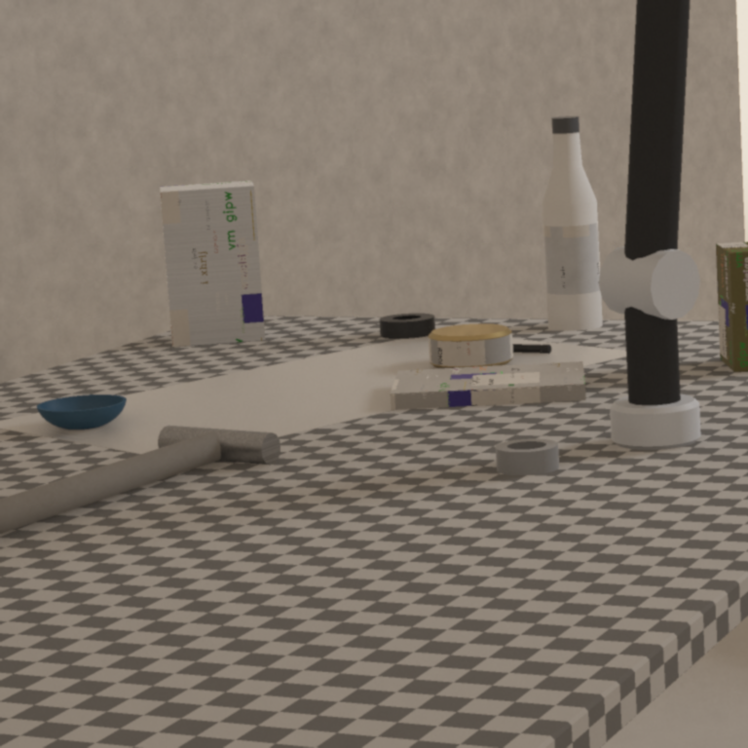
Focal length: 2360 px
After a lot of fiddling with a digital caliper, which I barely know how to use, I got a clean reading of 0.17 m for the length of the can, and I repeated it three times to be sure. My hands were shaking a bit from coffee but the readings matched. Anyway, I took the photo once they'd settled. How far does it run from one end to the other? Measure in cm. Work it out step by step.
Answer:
True size = 17.0 cm (from the question)
There's nothing to calculate: the length is 17.0 cm.
